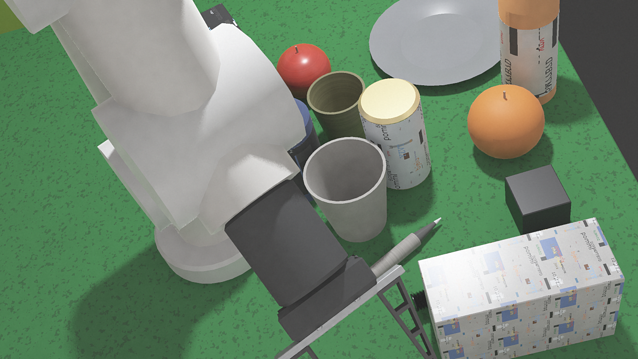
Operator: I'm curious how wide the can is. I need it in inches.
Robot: 2.5 inches
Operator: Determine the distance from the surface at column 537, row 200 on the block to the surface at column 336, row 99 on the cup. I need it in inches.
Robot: 11.1 inches
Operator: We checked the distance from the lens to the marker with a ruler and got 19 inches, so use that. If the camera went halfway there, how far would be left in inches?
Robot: 9.5 inches
